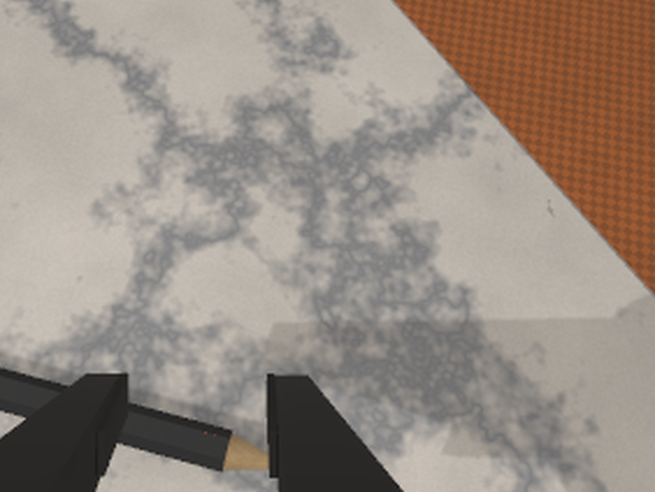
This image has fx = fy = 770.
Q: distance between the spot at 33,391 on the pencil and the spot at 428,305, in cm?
9.6
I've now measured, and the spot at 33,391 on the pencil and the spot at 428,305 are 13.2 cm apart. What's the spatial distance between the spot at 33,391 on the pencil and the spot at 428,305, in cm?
13.2
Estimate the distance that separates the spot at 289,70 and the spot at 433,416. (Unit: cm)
13.8
